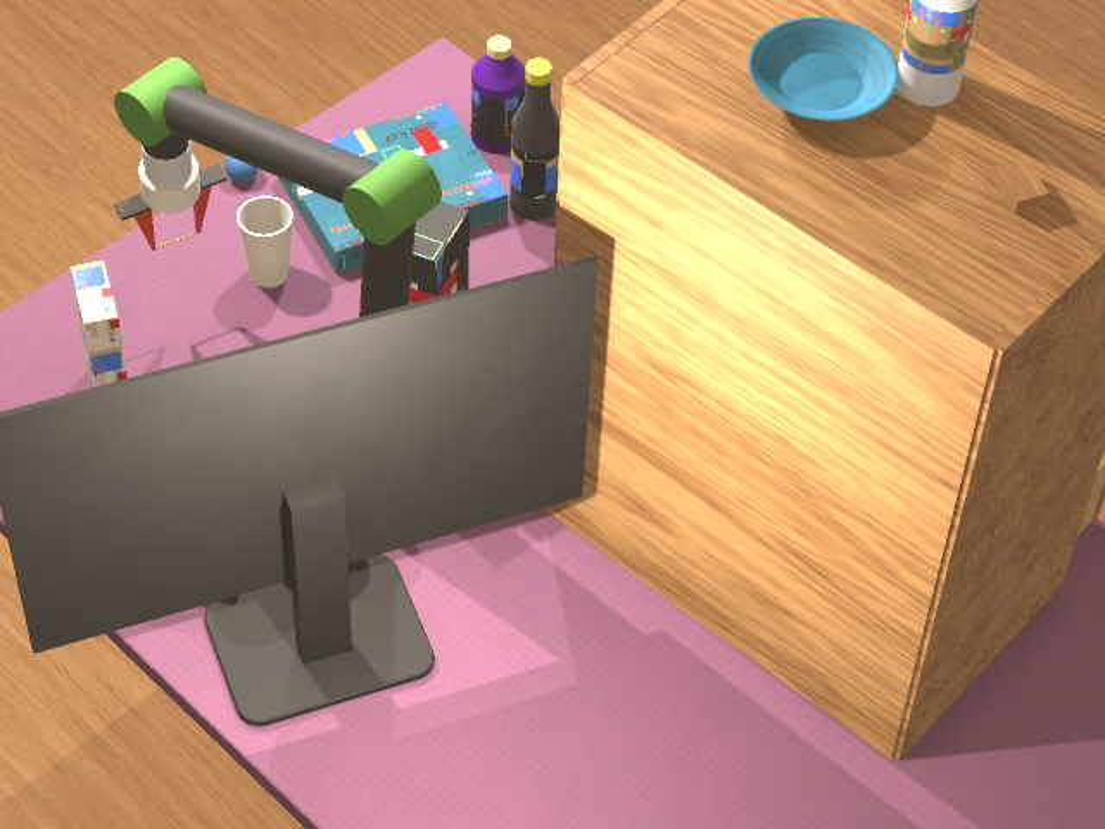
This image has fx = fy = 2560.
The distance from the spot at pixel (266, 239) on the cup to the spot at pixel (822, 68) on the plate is 0.9 m.
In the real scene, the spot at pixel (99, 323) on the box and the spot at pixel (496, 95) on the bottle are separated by 0.6 m, point to point.
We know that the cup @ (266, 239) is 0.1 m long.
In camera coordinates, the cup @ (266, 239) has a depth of 2.8 m.
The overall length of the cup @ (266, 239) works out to 0.1 m.
